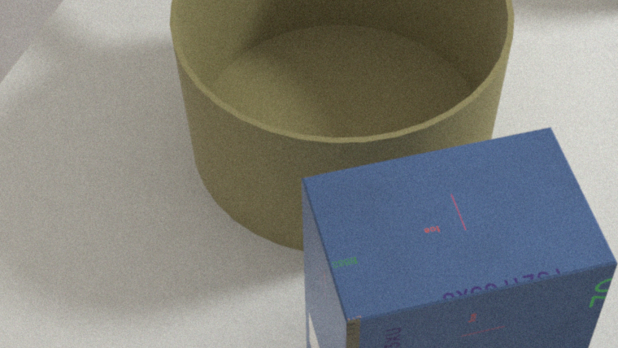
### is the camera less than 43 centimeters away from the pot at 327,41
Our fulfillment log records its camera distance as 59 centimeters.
no

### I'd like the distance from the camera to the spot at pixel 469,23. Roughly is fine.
55 centimeters from the camera.

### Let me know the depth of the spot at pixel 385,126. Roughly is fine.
Depth: 56 centimeters.

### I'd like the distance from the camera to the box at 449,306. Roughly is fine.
35 centimeters.

